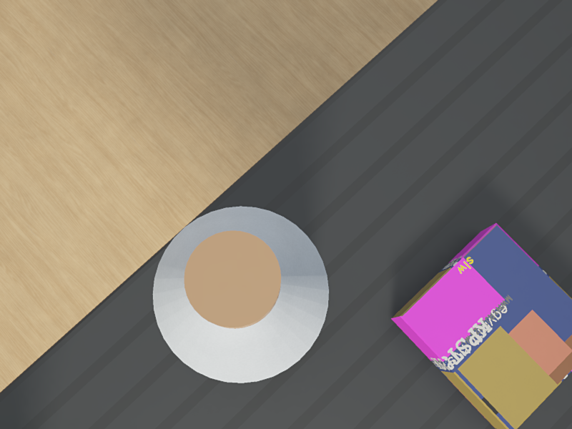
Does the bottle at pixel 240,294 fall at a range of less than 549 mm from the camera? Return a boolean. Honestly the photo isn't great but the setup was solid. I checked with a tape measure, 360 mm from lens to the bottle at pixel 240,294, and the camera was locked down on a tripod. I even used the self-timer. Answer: true
